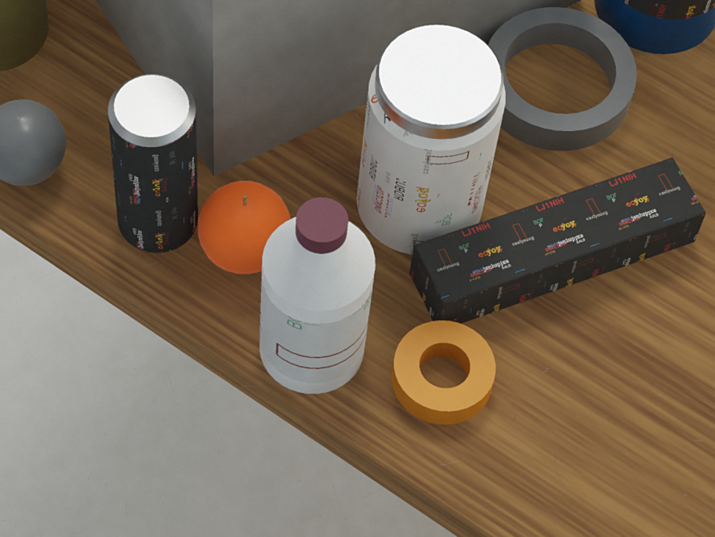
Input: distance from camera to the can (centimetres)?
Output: 119.2 centimetres, roughly.
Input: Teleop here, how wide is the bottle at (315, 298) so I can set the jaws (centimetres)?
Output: 6.5 centimetres
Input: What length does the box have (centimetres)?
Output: It's about 19 centimetres long.
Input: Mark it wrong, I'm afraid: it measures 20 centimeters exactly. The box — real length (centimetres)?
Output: 20 centimetres.
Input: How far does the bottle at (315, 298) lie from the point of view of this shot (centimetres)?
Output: It's 120.3 centimetres away.
